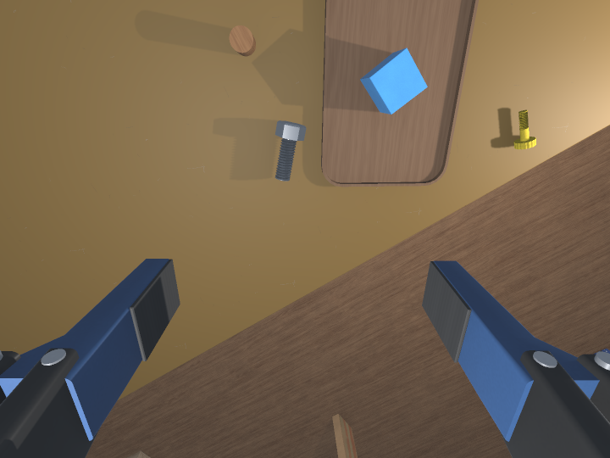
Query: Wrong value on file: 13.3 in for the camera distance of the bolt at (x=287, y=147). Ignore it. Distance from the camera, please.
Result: The z-distance from the camera to the bolt at (x=287, y=147) is 15 in.
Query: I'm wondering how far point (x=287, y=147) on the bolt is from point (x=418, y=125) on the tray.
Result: From point (x=418, y=125) on the tray to point (x=287, y=147) on the bolt it is 6.8 in.
